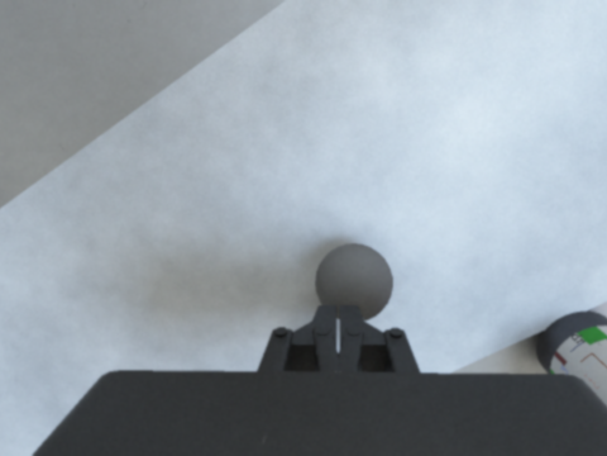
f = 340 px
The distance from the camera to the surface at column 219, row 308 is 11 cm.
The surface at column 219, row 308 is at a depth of 11 cm.
